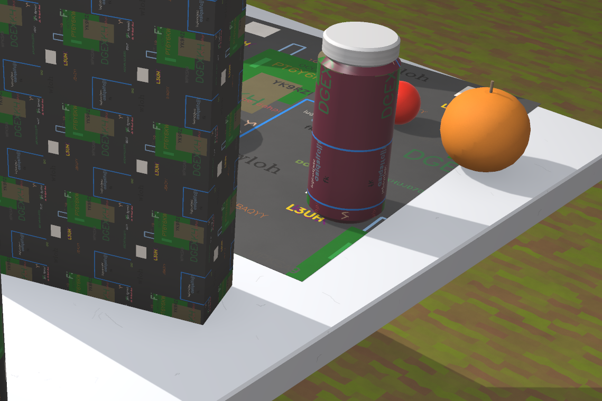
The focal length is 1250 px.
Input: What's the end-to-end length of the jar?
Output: 15.4 centimetres.
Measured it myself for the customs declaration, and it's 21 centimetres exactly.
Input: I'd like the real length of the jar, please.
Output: 21 centimetres.
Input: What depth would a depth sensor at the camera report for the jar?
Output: 126.7 centimetres.
